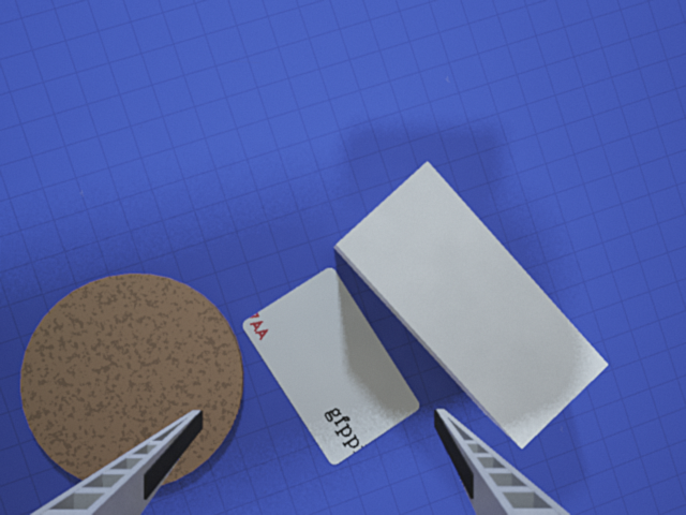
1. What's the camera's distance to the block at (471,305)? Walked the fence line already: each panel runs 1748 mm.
around 154 mm
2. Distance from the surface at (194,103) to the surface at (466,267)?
around 153 mm
